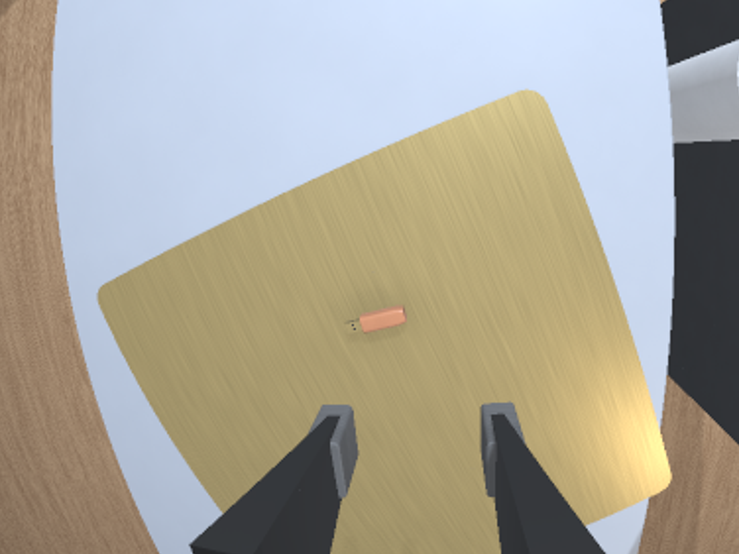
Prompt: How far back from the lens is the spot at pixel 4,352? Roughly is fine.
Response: The camera sees the spot at pixel 4,352 at a depth of 49 inches.

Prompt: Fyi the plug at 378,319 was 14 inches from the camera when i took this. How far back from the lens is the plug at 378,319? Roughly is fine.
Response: The camera is separated from the plug at 378,319 by 14 inches.

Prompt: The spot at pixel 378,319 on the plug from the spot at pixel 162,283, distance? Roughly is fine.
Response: The segment joining the spot at pixel 378,319 on the plug and the spot at pixel 162,283 has a length of 8 inches.

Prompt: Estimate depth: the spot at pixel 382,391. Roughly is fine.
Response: The camera is separated from the spot at pixel 382,391 by 15 inches.

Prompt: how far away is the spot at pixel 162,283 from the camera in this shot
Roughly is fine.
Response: The camera sees the spot at pixel 162,283 at a depth of 15 inches.

